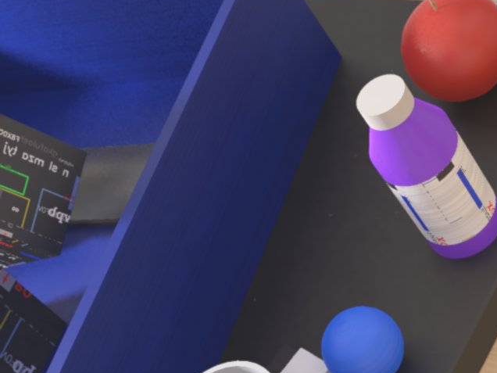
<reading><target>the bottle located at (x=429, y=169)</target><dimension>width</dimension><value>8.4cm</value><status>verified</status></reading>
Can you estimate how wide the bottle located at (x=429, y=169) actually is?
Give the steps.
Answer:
True size ≈ 8.4 cm (given)
There's nothing to calculate: the width is 8.4 cm.
